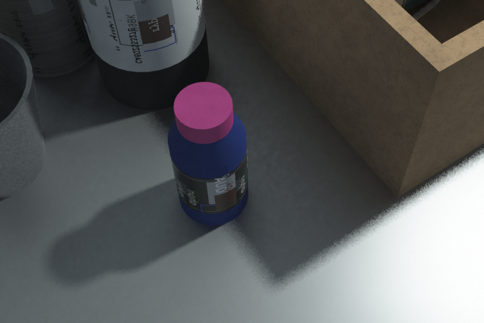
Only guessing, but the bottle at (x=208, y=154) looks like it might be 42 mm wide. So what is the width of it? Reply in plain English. The span of the bottle at (x=208, y=154) from edge to edge is 41 mm.
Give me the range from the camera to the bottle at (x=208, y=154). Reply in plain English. The distance between the lens and the bottle at (x=208, y=154) is 363 mm.
